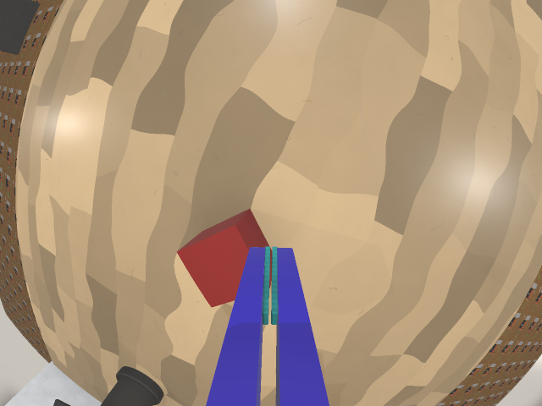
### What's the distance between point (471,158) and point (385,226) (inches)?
~4.5 in.

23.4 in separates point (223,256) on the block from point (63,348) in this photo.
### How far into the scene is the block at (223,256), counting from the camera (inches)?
~6.5 in.

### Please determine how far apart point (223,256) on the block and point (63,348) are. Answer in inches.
23.4 in.

